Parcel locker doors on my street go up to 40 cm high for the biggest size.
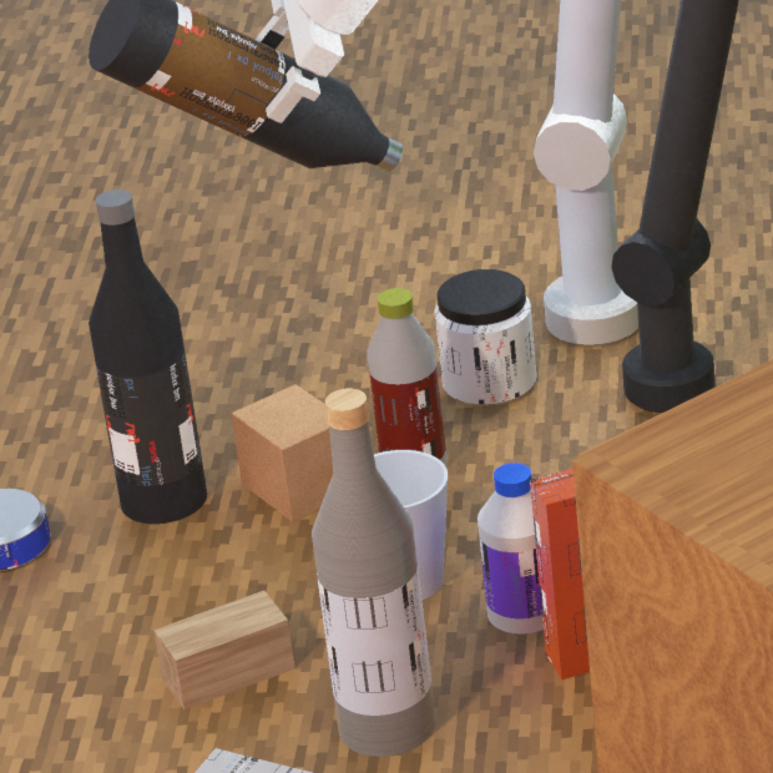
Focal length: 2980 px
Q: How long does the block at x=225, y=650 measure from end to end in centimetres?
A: Estimated 11 cm.
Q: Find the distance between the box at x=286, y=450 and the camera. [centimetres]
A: 254 cm or so.
